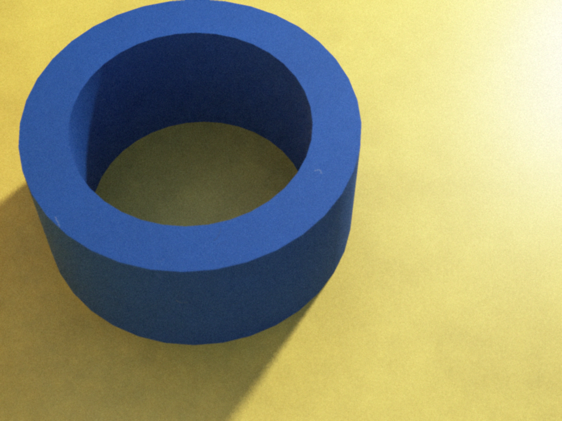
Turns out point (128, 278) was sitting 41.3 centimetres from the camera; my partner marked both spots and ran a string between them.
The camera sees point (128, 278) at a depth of 41.3 centimetres.
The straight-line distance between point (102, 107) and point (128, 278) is 10.2 centimetres.
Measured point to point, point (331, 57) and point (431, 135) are 8.7 centimetres apart.
